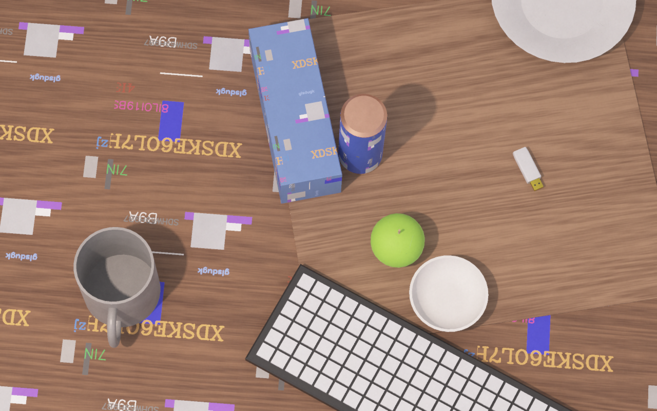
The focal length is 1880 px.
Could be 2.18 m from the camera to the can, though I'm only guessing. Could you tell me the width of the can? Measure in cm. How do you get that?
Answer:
Distance from the camera ~ 214.0 cm
Opposite edges: (339, 132), (384, 135)
Size in the image = sqrt((384 - 339)**2 + (135 - 132)**2) = 45 px
True size = distance from the camera * size in the image / focal length = 214.0 * 45 / 1880 = 5.1 cm
